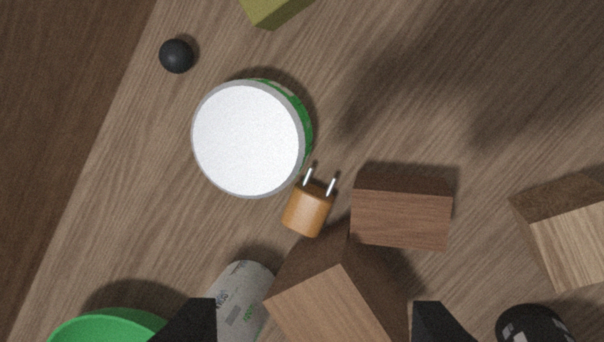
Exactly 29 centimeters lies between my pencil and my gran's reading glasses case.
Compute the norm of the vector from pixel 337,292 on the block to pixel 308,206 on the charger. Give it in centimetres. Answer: 7
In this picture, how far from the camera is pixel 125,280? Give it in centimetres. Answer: 37.2
